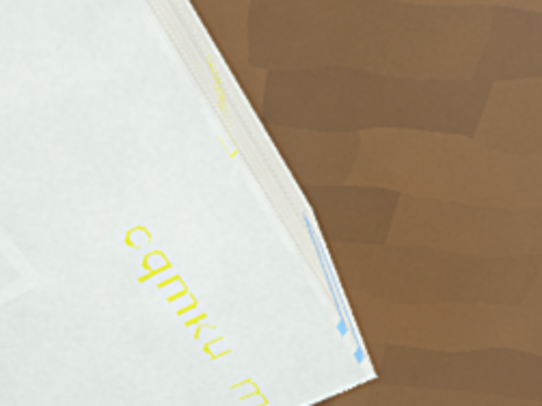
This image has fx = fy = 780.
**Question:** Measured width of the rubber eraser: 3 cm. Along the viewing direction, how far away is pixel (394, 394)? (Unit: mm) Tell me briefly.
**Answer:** Its depth is about 152 mm.

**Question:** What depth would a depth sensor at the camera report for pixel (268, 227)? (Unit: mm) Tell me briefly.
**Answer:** 82 mm or so.

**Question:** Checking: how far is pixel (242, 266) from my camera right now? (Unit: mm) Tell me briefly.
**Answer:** 84 mm, roughly.

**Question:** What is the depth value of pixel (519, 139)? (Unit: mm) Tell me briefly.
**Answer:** Estimated at 130 mm.

